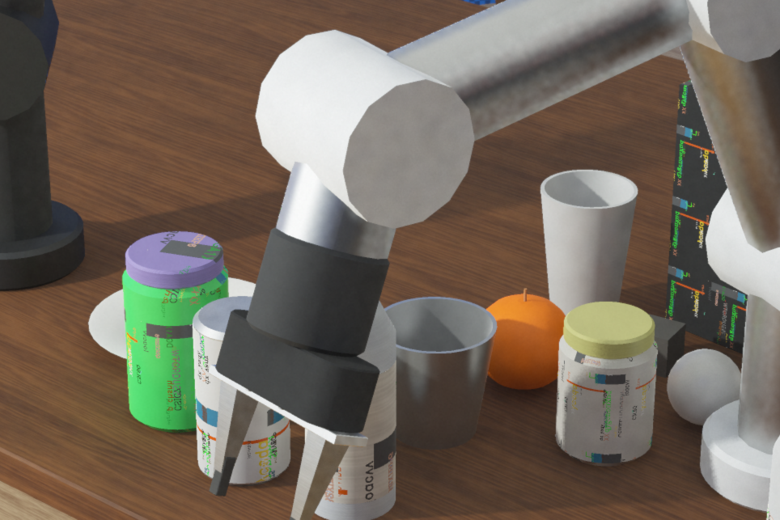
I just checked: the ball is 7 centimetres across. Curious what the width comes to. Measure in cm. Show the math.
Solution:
Real span ≈ 7.0 cm (given)
No estimate is needed, so the answer is 7.0 cm.
